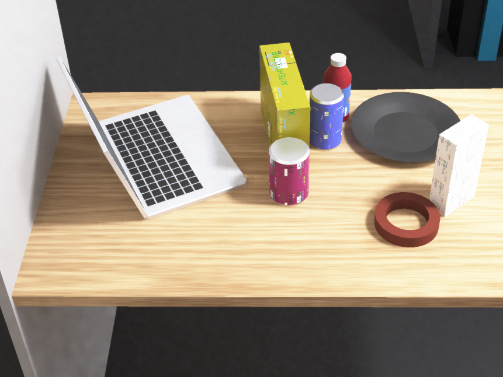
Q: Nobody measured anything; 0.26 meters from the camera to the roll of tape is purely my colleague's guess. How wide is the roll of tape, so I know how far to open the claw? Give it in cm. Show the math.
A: Depth ~ 147.8 cm
Edges: (374, 216), (439, 223)
Size in the image = sqrt((439 - 374)**2 + (223 - 216)**2) = 65 px
Focal length ~ 840 px
True size = depth * size in the image / focal length = 147.8 * 65 / 840 = 11.4 cm
